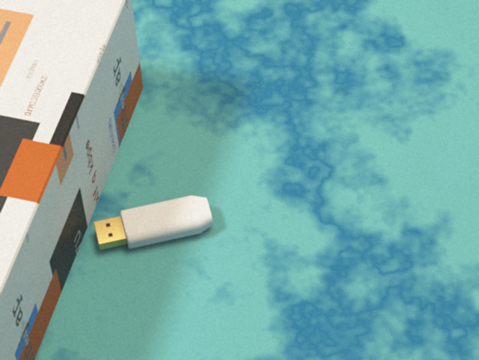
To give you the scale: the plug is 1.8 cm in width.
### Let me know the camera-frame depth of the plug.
~74.4 cm

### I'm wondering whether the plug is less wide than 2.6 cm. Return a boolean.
True

